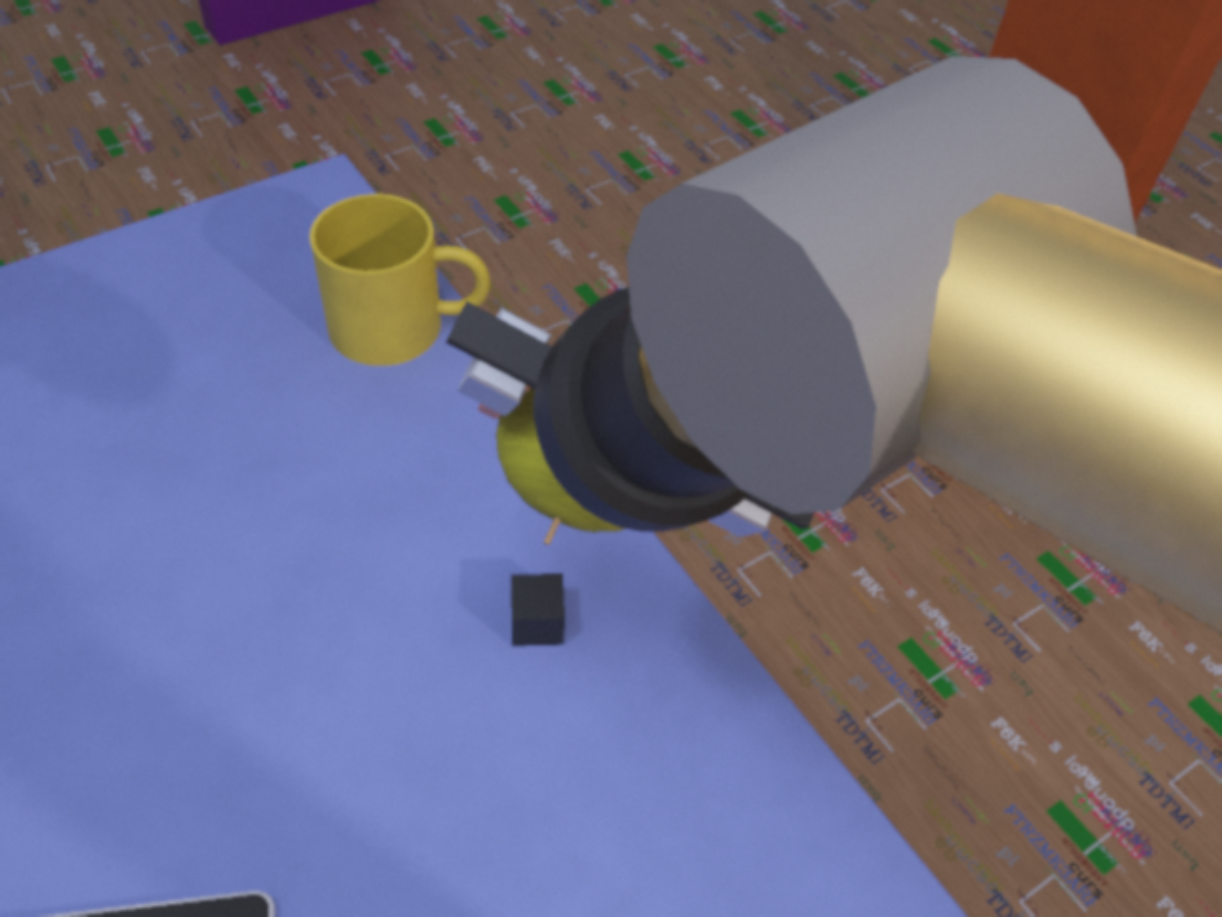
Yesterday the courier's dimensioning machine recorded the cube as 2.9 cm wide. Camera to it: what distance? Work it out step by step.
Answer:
Physical size ≈ 2.9 cm (given)
Edge pixels: (512, 609), (564, 609)
Apparent size = 564 - 512 = 52 px
Focal length ≈ 1150 px
Distance = focal length × physical size / apparent size = 1150 × 2.9 / 52 = 64.1 cm
